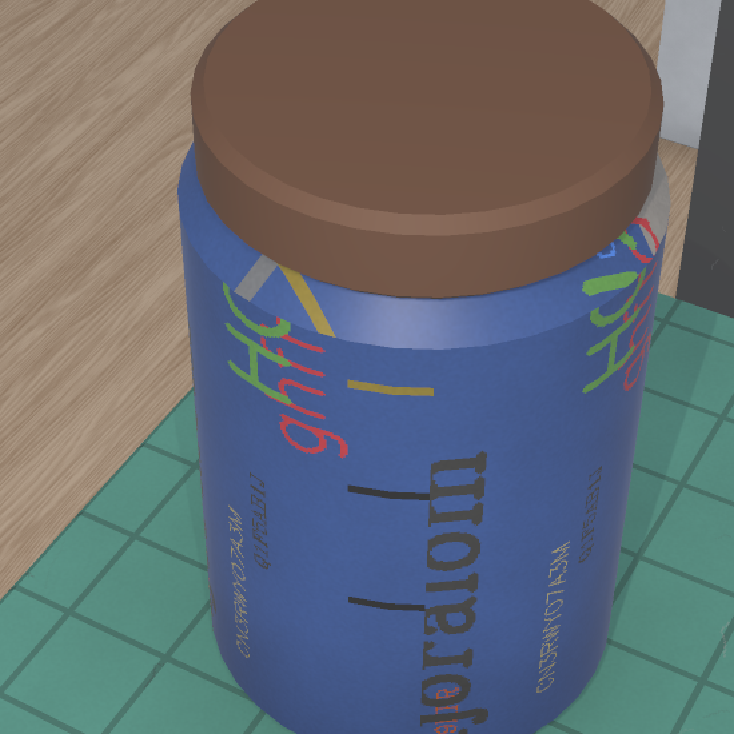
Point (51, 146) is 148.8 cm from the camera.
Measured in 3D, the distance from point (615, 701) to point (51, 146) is 126.9 cm.
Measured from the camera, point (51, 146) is 148.8 cm away.
